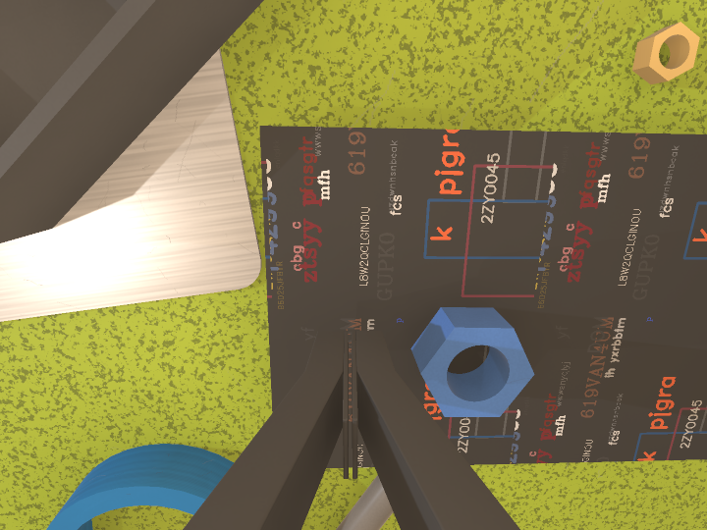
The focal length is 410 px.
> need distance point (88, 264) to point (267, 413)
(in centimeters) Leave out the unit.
9.5
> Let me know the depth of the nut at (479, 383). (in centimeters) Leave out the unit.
14.1
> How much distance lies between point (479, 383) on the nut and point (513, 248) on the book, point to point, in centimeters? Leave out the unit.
4.8
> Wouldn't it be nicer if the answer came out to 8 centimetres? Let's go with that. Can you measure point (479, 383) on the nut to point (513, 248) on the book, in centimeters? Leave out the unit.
4.8
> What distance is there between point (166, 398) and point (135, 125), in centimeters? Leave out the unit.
11.3
